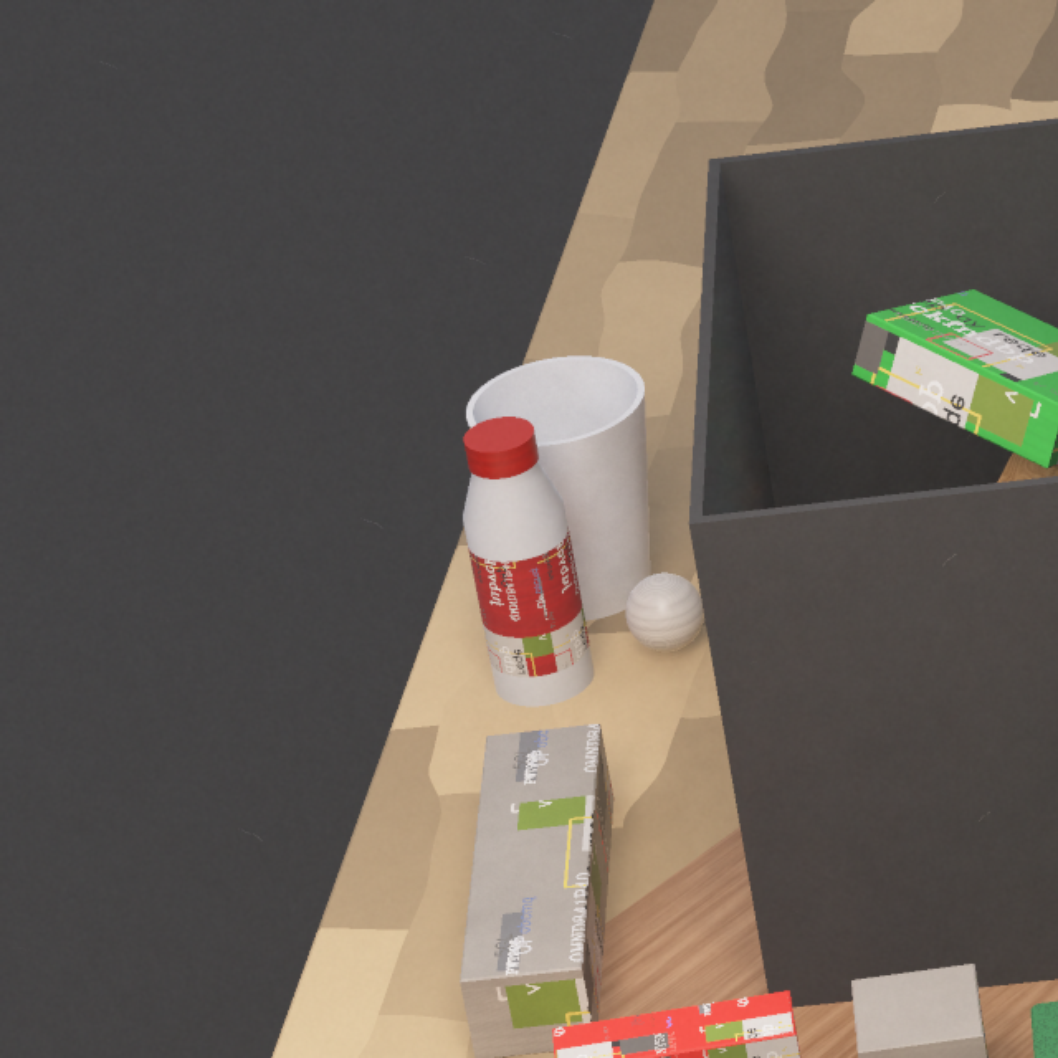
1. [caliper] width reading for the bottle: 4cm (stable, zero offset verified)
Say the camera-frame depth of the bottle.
223cm
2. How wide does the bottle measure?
4cm
